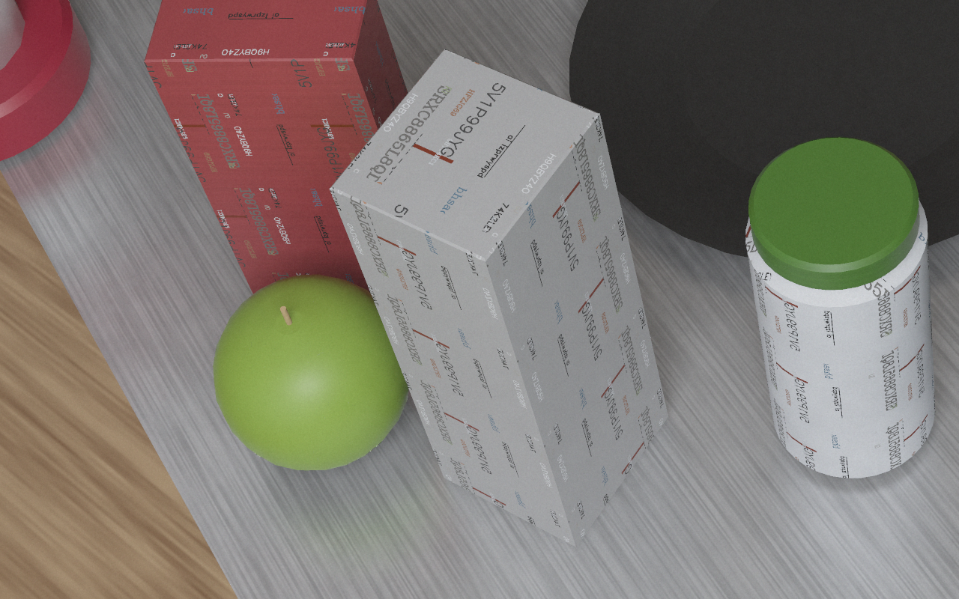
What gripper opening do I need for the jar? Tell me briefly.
Just about 6.4 cm.
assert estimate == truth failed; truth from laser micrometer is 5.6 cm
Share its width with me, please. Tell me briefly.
No need to estimate: it's 5.6 cm.
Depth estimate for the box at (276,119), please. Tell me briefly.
The camera is 78.9 cm from the box at (276,119).
